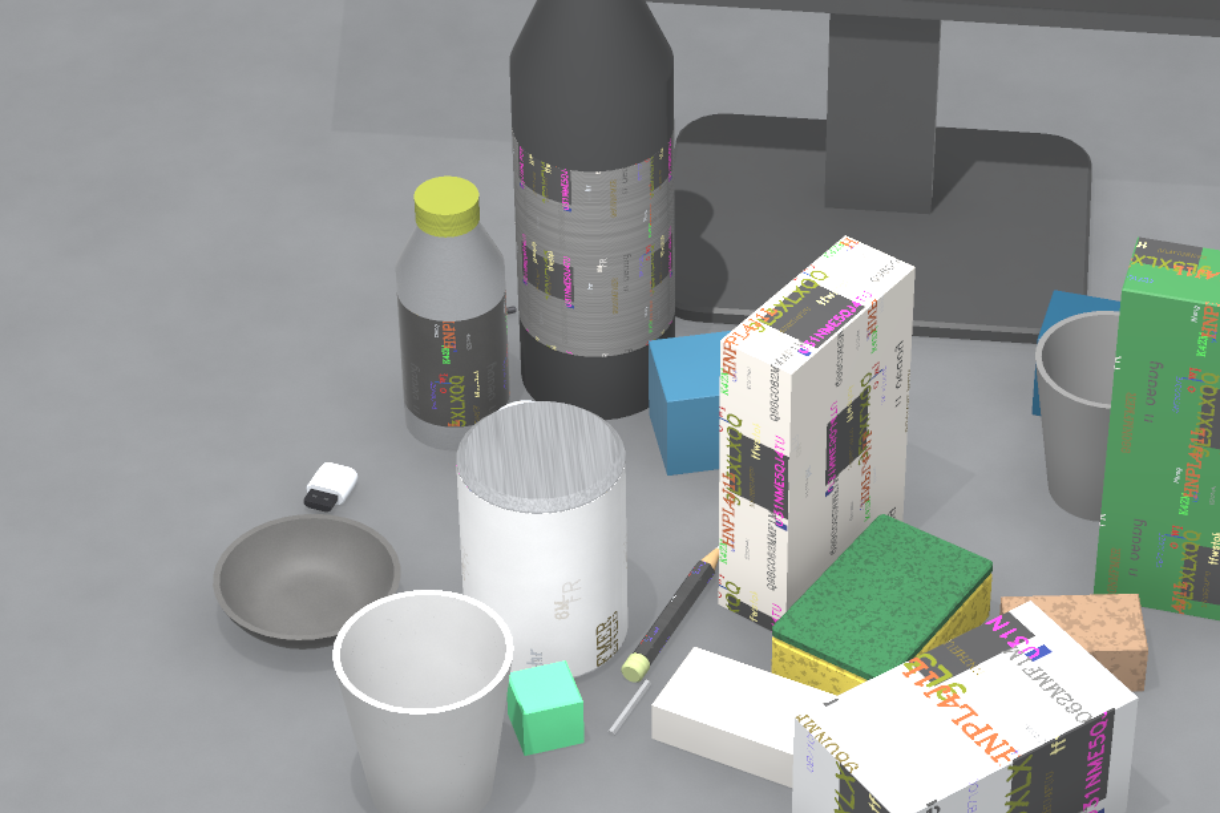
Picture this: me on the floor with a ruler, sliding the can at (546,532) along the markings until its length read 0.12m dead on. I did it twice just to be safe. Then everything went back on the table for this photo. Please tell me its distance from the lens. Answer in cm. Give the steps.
True size = 12.0 cm (your figure)
Endpoints: (540, 401), (543, 664)
Apparent size = √((543 - 540)² + (664 - 401)²) = 263 px
Focal length ≈ 3850 px
Depth = focal length × true size / apparent size = 3850 × 12.0 / 263 = 175.7 cm
